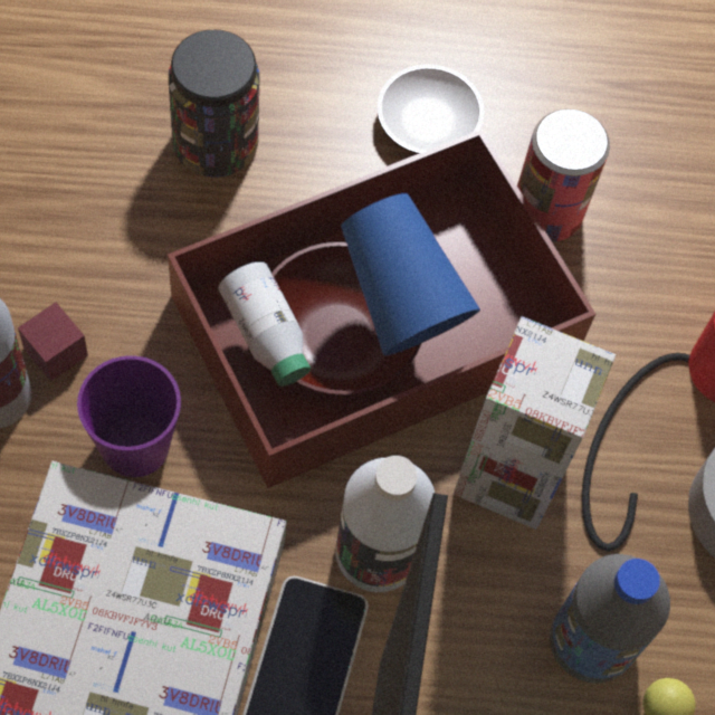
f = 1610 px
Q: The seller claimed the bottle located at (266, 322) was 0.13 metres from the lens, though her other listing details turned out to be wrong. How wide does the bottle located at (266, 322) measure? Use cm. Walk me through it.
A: Depth ≈ 131.6 cm
Endpoints: (243, 337), (291, 312)
Size in pixels = √((291 − 243)² + (337 − 312)²) = 54 px
Physical size = depth × size in pixels / focal length = 131.6 × 54 / 1610 = 4.4 cm
